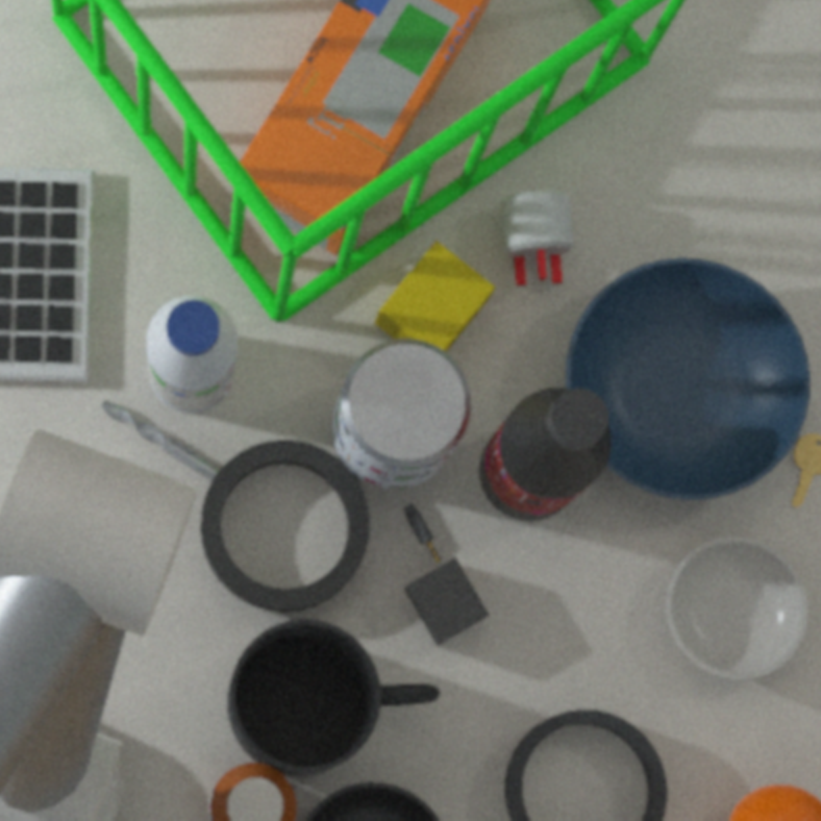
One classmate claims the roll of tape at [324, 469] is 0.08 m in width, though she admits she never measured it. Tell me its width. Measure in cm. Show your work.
Depth ≈ 175.2 cm
Edges: (201, 526), (369, 526)
Size in pixels = 369 - 201 = 168 px
Focal length ≈ 2970 px
True size = depth · size in pixels / focal length = 175.2 · 168 / 2970 = 9.9 cm
